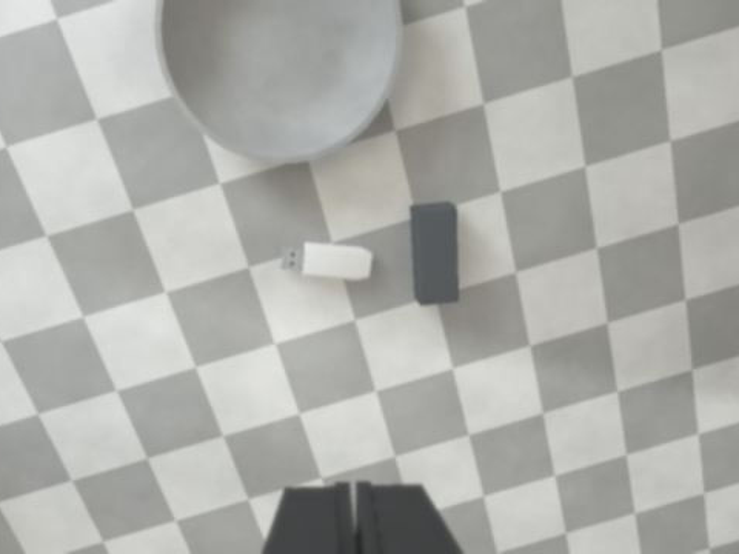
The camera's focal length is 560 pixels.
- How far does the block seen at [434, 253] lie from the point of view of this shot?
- 302 mm
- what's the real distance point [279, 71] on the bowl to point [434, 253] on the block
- 122 mm
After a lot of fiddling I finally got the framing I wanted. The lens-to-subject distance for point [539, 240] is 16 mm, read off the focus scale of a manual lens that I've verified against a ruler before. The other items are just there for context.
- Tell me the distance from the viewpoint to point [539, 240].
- It looks closer to 328 mm, so I'd double-check that 16 mm.
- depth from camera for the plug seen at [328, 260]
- 304 mm
